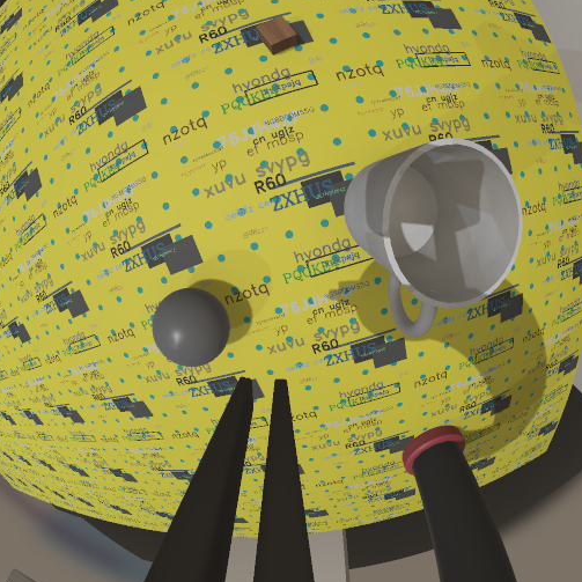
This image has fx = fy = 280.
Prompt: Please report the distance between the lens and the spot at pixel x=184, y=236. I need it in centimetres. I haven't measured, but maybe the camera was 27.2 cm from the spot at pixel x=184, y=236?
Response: 22.7

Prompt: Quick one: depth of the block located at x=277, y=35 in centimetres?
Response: 15.3

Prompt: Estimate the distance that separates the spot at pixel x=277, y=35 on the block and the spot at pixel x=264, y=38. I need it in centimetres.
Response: 1.1

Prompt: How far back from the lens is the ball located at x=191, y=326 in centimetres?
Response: 18.9

